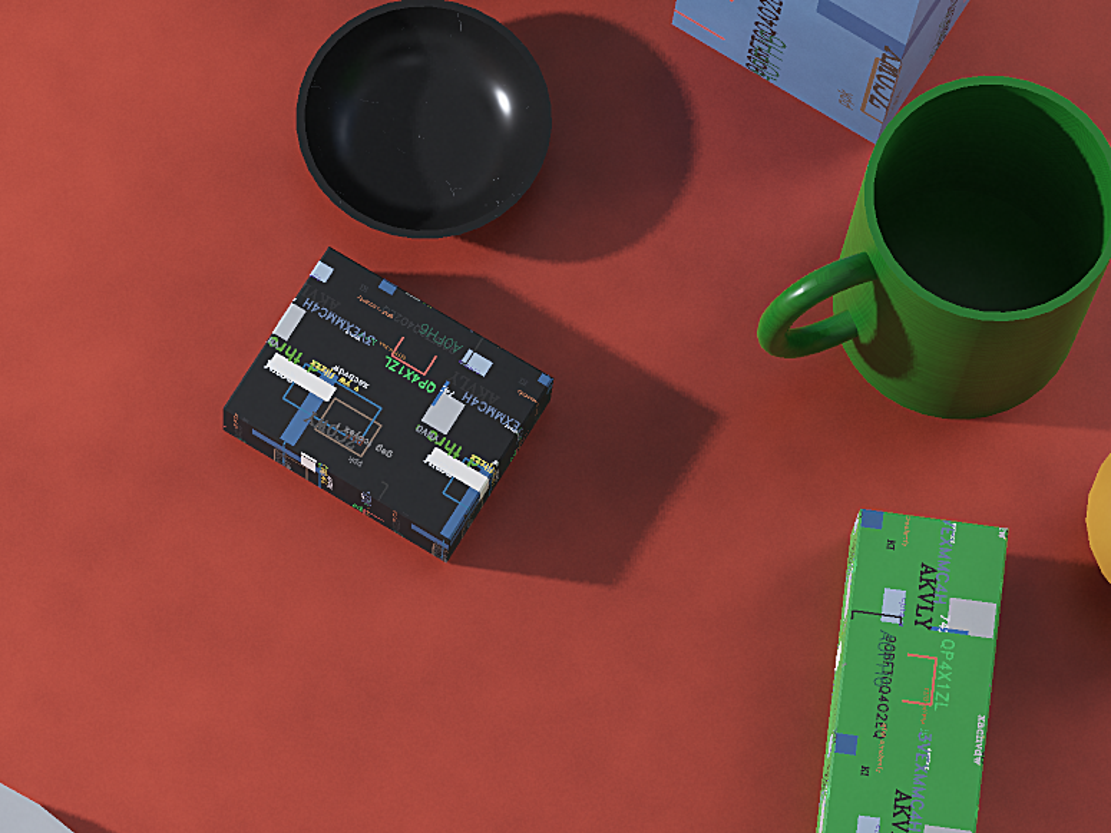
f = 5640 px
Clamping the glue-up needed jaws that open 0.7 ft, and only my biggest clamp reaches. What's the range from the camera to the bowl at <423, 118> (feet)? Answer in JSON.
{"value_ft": 6.4}
